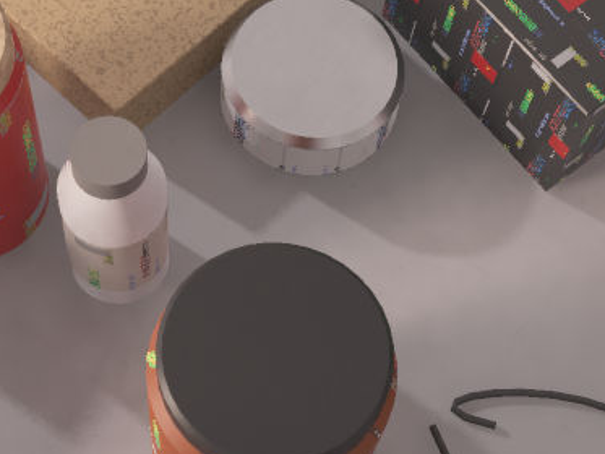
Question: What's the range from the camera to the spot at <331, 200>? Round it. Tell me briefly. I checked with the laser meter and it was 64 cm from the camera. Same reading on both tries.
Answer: The depth is 64 cm.

